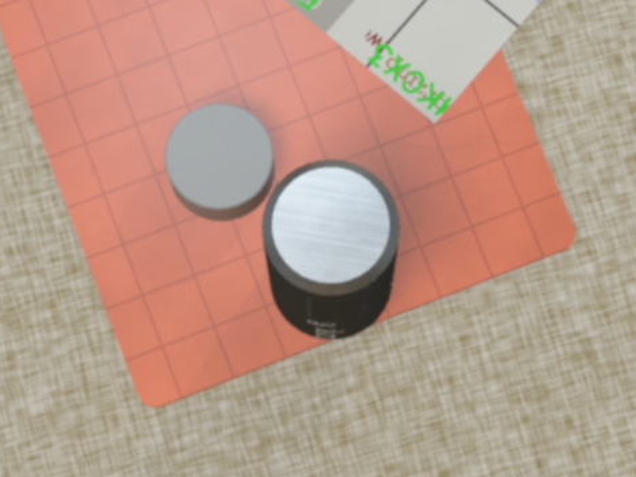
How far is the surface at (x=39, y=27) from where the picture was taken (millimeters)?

1133 mm.

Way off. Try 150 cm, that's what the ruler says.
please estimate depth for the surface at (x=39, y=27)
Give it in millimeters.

1500 mm.

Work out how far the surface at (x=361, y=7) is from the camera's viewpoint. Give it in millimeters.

1500 mm.

